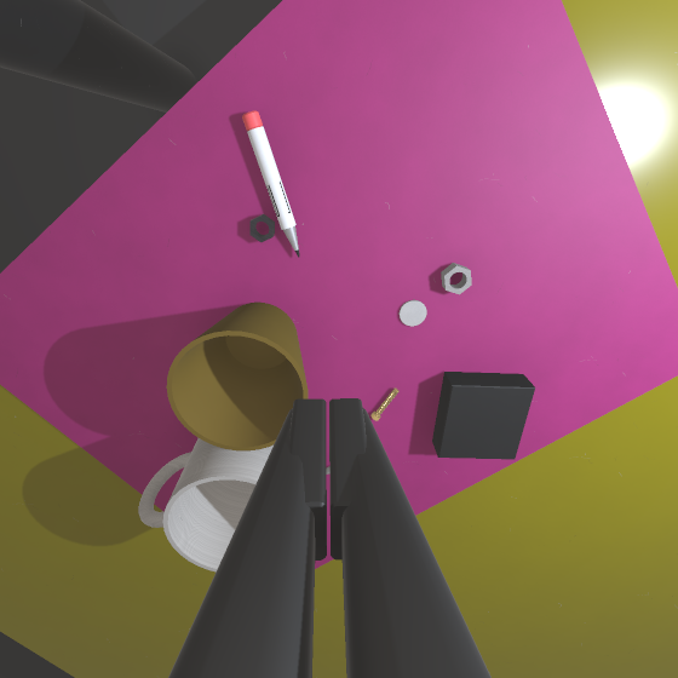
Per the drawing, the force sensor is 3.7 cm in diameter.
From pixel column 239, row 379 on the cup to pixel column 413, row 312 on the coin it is 14.4 cm.
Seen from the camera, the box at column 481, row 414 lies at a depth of 32.7 cm.
